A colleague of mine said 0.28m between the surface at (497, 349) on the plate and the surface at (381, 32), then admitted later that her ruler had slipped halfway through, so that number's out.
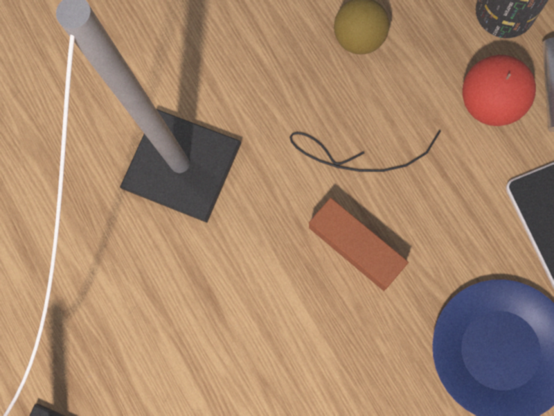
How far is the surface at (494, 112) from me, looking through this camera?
Roughly 0.81m

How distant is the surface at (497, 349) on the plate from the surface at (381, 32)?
Roughly 0.39m

